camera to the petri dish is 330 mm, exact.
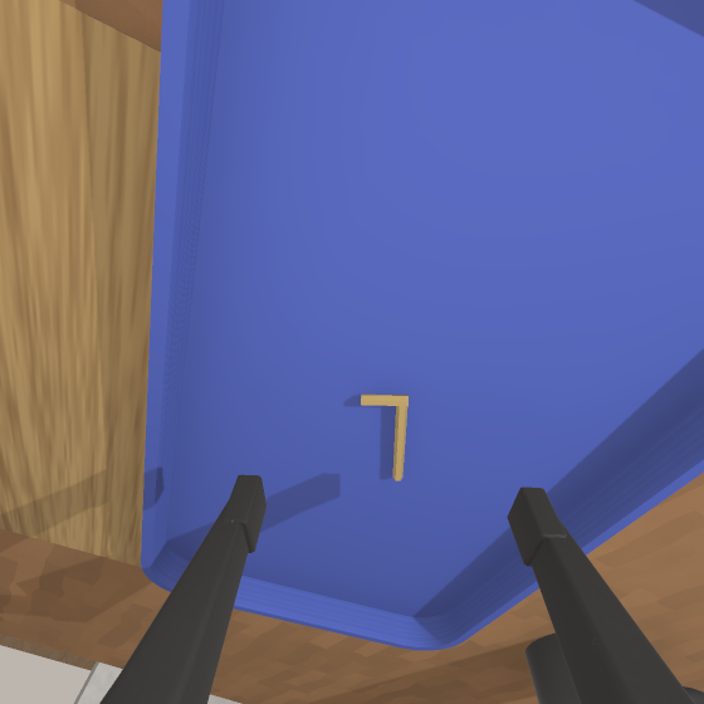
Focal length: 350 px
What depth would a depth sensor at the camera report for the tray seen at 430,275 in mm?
Around 102 mm.

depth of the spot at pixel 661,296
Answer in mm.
Around 100 mm.

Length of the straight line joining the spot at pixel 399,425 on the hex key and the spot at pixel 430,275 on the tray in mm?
Around 57 mm.

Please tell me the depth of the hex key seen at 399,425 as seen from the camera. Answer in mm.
Around 129 mm.

